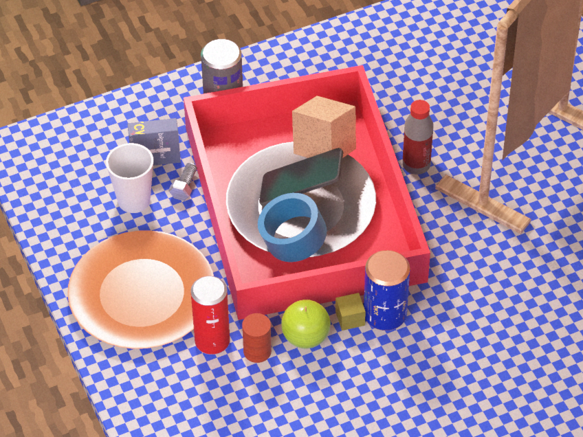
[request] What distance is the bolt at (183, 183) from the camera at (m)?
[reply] 3.05
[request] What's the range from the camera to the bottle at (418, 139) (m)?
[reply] 3.03
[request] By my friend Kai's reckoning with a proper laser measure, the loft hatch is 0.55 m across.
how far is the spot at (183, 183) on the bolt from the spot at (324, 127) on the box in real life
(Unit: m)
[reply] 0.24
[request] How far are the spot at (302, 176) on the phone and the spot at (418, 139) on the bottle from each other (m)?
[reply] 0.19
